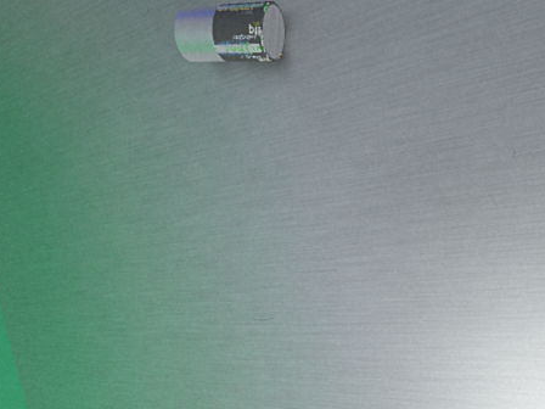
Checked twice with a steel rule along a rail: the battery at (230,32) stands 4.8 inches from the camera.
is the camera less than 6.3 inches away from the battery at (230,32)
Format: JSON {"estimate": true}
